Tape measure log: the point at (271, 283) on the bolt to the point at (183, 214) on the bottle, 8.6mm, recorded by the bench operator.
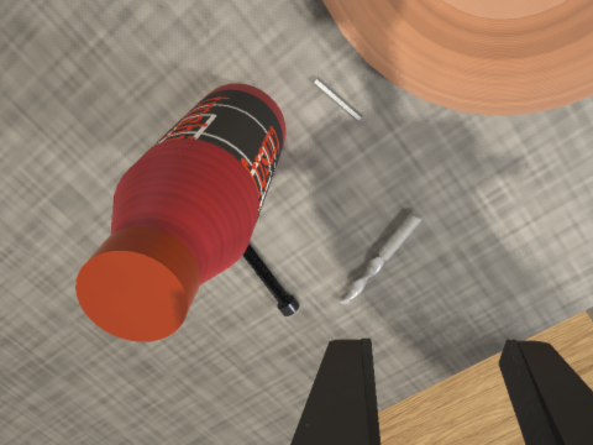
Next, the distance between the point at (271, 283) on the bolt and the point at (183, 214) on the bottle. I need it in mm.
Roughly 160mm. The 8.6mm figure must have the wrong number or unit.
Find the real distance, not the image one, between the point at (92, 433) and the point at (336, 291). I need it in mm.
~234mm
